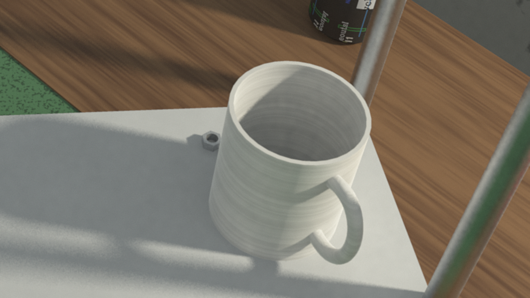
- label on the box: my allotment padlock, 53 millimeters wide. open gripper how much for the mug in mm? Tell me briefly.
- Around 90 millimeters across.
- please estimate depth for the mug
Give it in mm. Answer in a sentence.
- It's roughly 622 millimeters from the lens.
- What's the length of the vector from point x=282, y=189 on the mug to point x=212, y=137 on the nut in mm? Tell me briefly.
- Looks like 128 millimeters.
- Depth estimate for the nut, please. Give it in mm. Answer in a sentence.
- It's about 735 millimeters away.
